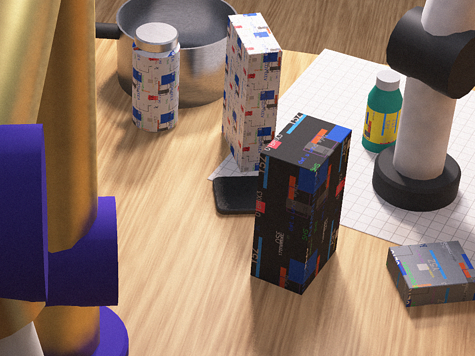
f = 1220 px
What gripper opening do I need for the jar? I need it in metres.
0.06 m
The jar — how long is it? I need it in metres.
About 0.15 m.
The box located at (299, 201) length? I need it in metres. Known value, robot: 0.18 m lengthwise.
0.18 m.
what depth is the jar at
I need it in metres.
The depth is 1.44 m.
